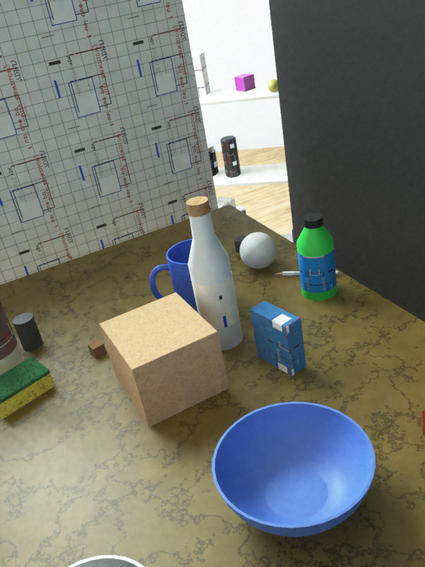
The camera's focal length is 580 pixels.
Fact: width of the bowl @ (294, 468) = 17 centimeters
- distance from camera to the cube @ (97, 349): 94.4 centimeters.
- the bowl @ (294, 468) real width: 17 centimeters.
